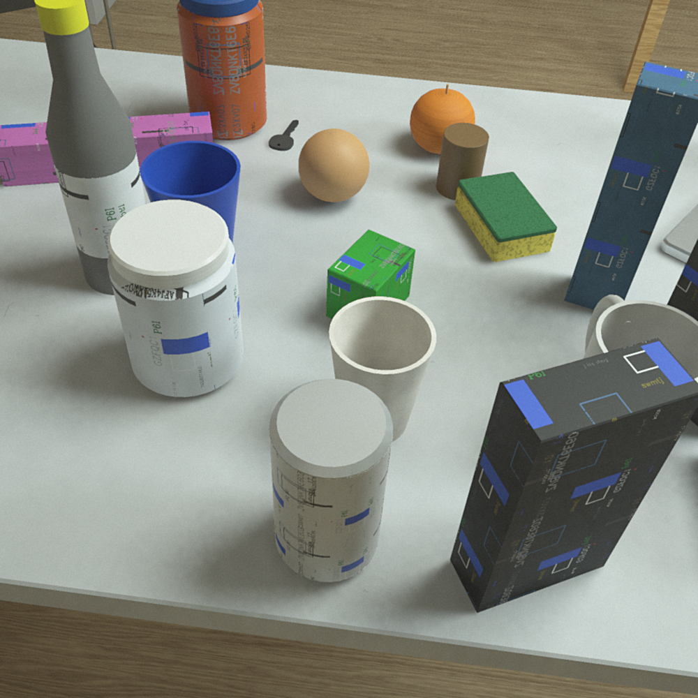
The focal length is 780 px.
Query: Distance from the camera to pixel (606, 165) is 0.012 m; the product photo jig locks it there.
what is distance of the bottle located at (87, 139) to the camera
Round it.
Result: ~0.54 m
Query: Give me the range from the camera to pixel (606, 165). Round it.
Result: It looks closer to 0.81 m, so I'd double-check that 0.012 m.
